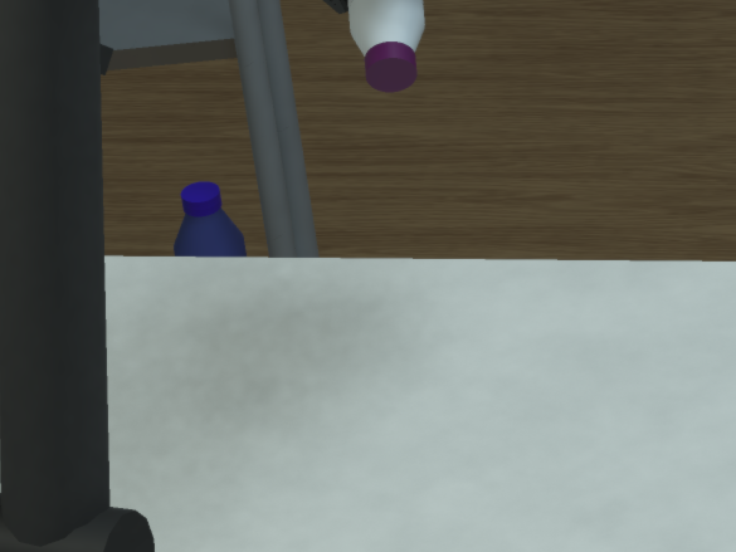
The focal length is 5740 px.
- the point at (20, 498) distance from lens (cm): 300
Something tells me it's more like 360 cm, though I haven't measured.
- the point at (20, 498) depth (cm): 300
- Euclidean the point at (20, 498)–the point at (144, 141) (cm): 240
